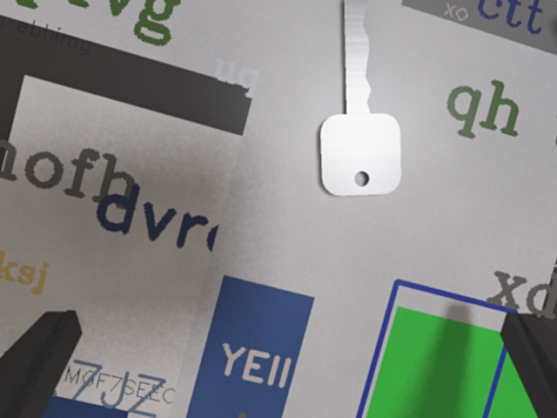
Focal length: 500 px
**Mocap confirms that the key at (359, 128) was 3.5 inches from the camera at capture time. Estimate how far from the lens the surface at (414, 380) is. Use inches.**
Approximately 3.8 inches.

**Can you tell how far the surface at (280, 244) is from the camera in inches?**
Approximately 3.6 inches.

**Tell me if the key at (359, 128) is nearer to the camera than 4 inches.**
Yes.

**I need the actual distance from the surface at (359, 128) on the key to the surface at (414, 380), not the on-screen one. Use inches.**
Approximately 1.9 inches.

